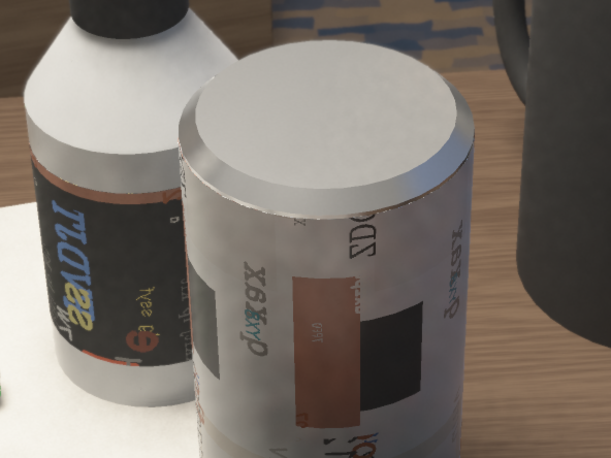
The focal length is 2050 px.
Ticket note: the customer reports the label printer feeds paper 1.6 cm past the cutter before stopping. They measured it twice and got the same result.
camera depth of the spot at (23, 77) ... 173 cm
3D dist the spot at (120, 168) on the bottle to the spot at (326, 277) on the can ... 9 cm
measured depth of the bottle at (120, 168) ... 51 cm
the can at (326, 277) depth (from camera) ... 44 cm
